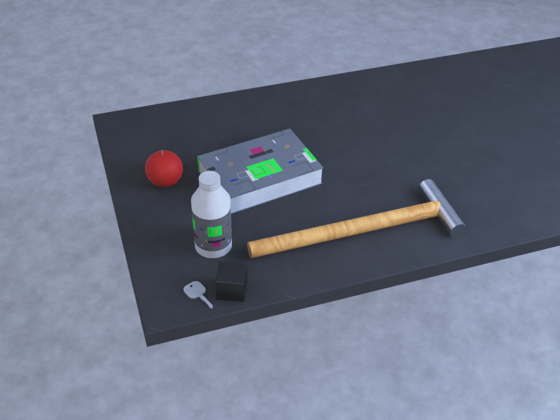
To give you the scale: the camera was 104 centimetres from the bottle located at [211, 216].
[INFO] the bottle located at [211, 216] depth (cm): 104
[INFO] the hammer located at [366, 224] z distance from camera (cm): 113
